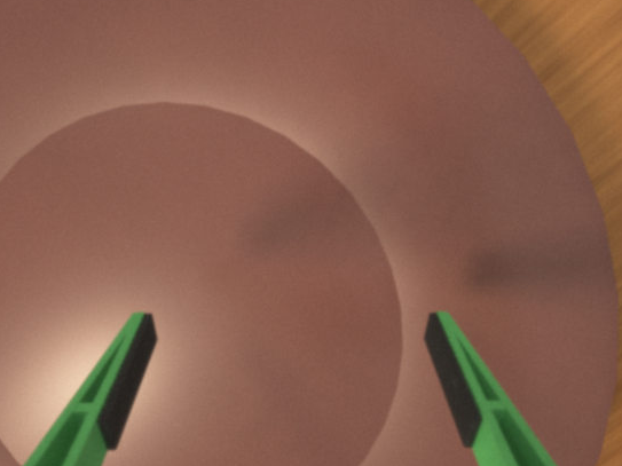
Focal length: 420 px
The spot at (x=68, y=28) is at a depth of 120 mm.
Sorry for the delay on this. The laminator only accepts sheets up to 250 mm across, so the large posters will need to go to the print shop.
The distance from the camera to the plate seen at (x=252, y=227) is 131 mm.
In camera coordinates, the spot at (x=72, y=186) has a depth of 133 mm.
